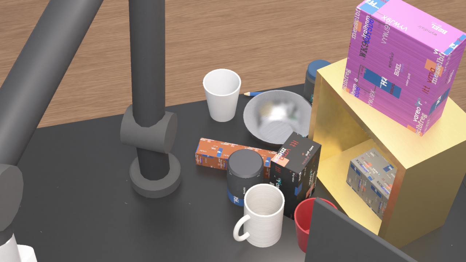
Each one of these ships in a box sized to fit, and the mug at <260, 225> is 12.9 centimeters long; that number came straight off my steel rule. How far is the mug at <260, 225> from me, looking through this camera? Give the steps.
Physical size ≈ 12.9 cm (your figure)
Edges: (253, 245), (270, 184)
Size in the image = √((270 - 253)² + (245 - 184)²) = 63 px
Focal length ≈ 700 px
Distance = focal length · physical size / size in the image = 700 · 12.9 / 63 = 143.3 cm
